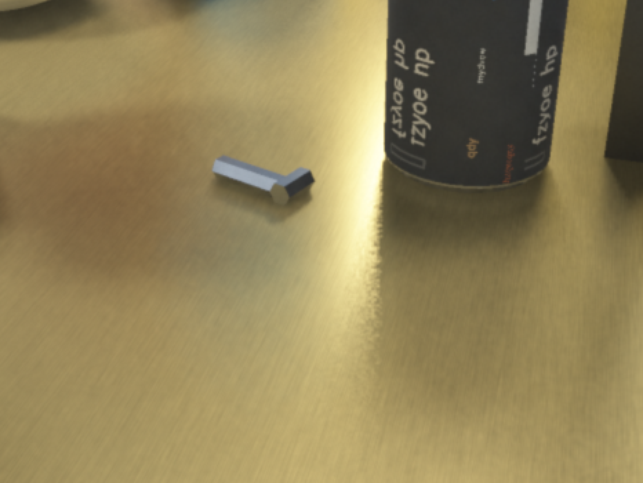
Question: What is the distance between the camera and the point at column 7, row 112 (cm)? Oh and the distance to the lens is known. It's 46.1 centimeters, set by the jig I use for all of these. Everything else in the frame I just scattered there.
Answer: 46.1 centimeters

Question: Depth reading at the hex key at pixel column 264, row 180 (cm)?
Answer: approx. 39.1 centimeters

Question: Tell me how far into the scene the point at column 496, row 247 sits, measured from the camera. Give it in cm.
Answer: approx. 36.2 centimeters

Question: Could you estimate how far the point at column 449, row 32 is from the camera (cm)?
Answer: approx. 36.3 centimeters

